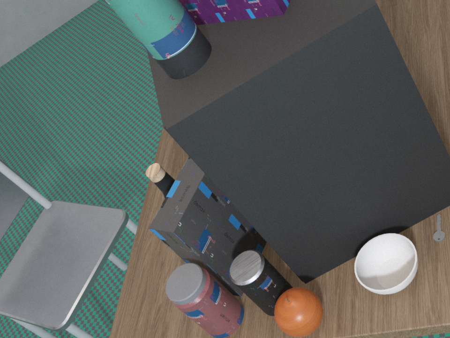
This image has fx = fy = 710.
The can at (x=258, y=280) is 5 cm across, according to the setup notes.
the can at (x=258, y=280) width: 5 cm
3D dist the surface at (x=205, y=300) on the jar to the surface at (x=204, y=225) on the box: 10 cm
